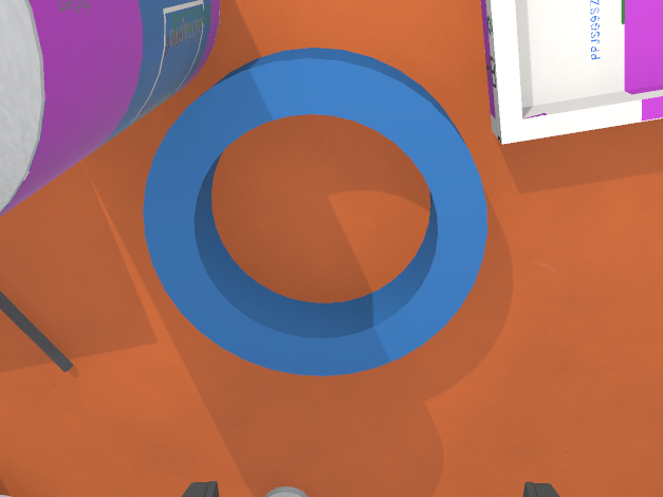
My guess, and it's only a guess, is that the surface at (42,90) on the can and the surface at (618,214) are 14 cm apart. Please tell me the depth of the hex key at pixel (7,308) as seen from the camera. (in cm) 23.7 cm
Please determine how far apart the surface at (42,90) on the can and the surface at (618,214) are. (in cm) 18.8 cm
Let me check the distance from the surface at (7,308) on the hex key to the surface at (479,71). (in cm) 18.7 cm
